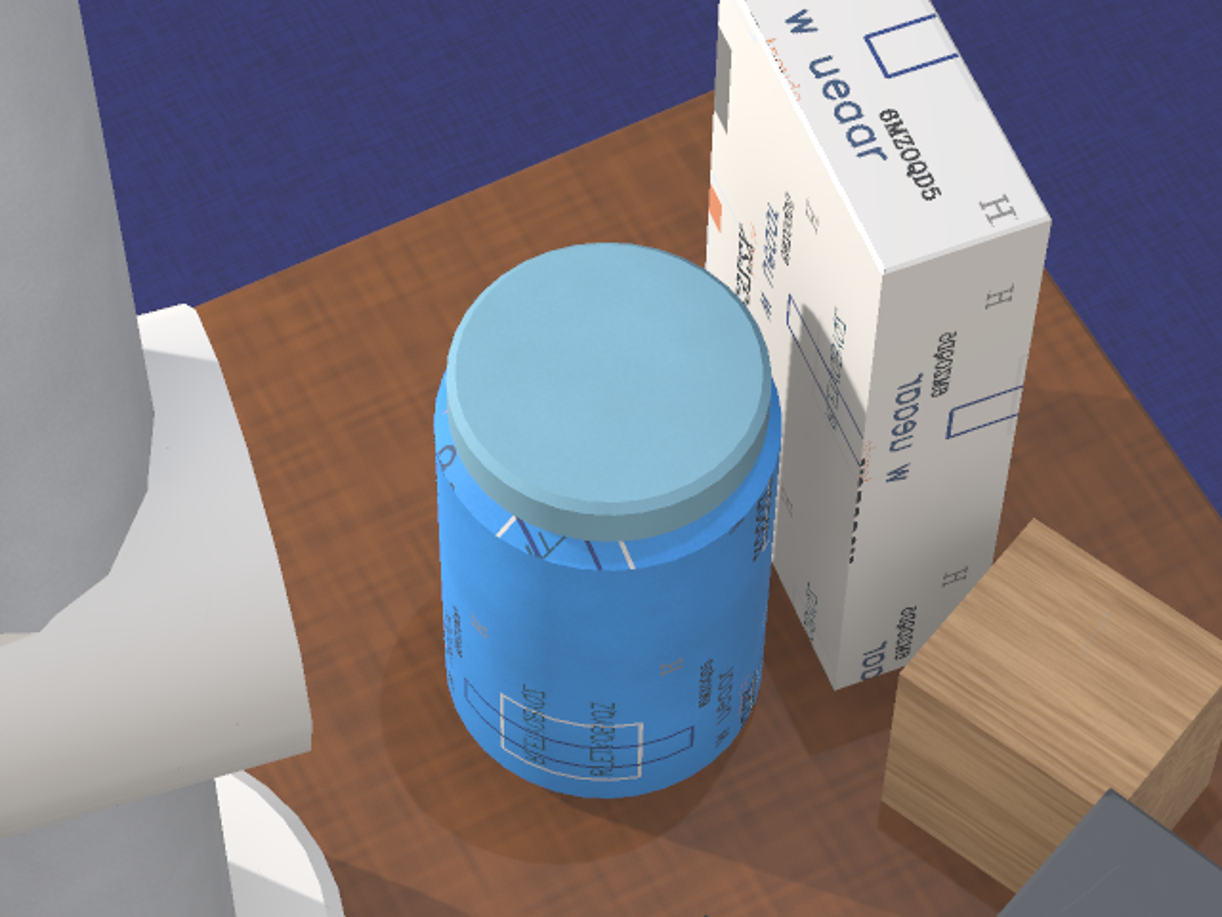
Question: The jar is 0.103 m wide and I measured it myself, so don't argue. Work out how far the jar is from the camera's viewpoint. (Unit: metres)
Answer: 1.217

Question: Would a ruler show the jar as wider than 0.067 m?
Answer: yes

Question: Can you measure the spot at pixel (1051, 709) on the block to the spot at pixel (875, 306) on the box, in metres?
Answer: 0.164

